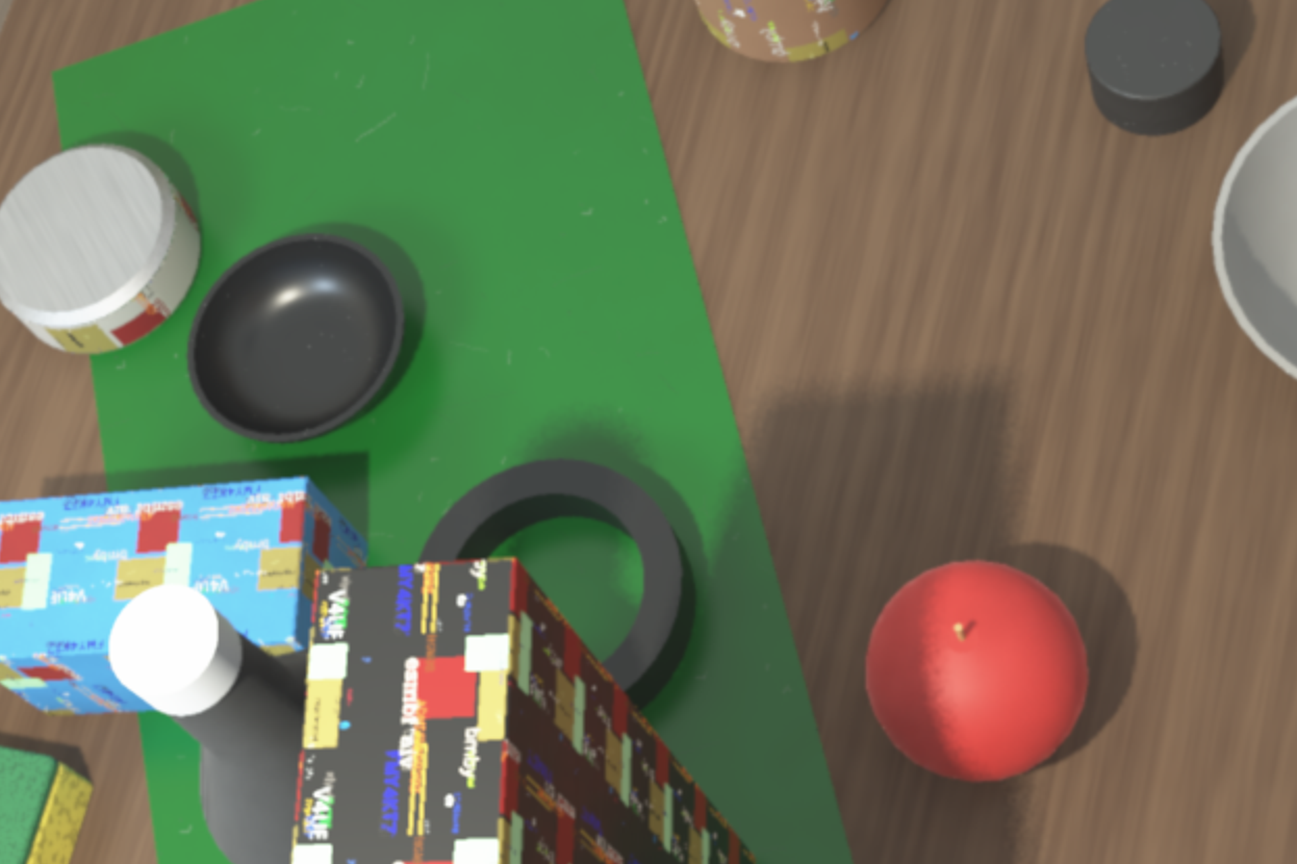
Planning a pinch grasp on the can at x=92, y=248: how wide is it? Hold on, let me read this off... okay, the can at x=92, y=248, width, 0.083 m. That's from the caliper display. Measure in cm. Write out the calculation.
True span ≈ 8.3 cm (from the question)
No estimate is needed, so the answer is 8.3 cm.
